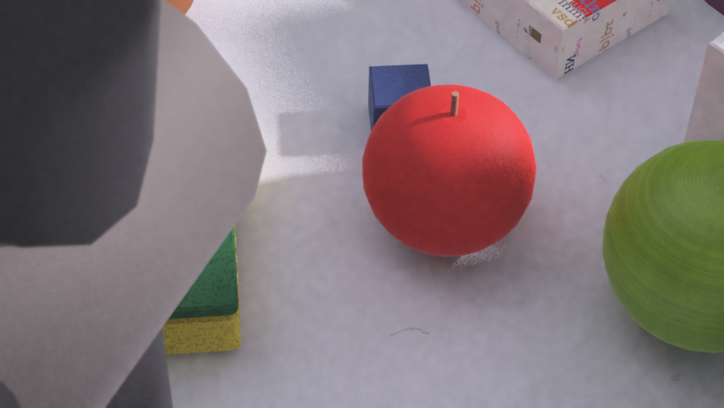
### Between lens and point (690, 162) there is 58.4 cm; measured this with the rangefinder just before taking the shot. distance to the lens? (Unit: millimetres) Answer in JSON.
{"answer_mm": 584}

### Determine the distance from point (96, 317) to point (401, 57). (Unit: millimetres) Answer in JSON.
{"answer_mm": 391}

